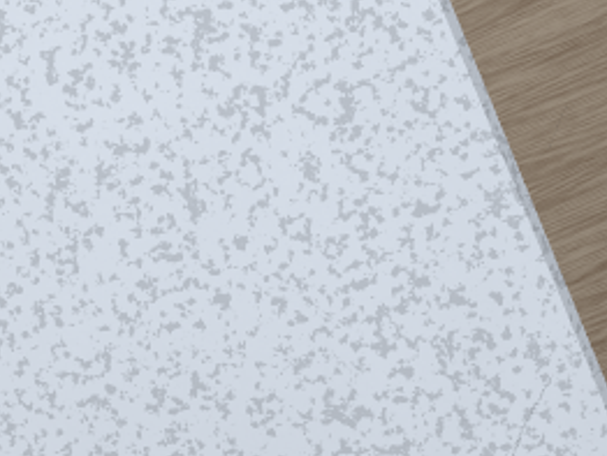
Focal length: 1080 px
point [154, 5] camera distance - 17.2 centimeters.
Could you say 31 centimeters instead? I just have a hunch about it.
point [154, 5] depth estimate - 17.2 centimeters.
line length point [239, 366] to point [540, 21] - 80.5 centimeters.
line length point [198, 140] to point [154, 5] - 2.2 centimeters.
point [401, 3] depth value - 17.3 centimeters.
